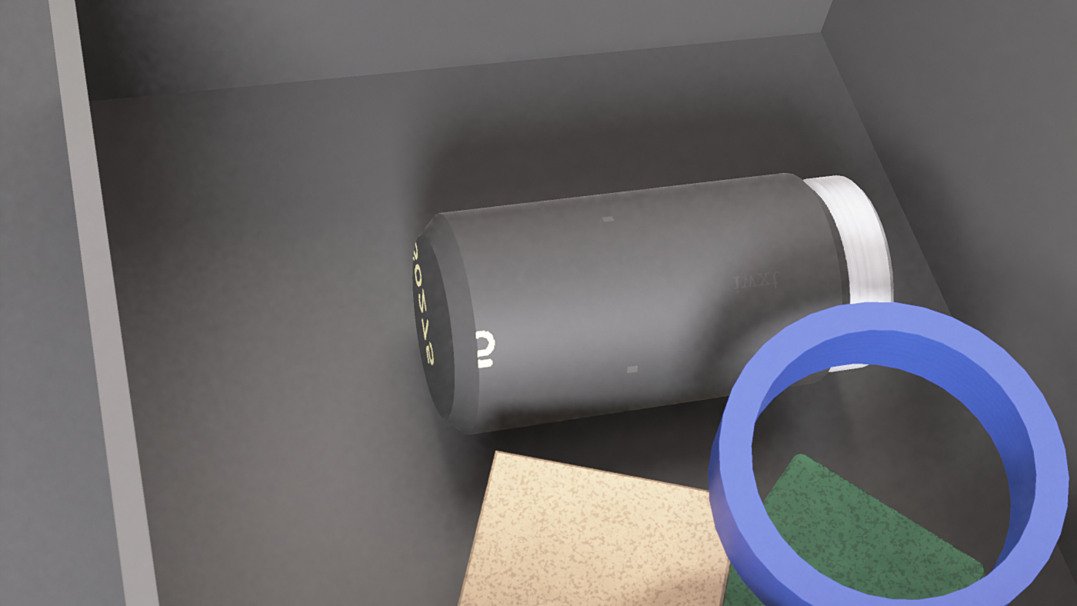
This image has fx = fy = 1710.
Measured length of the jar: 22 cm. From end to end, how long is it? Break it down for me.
Physical size ≈ 22.0 cm (your figure)
So the length is 22.0 cm.
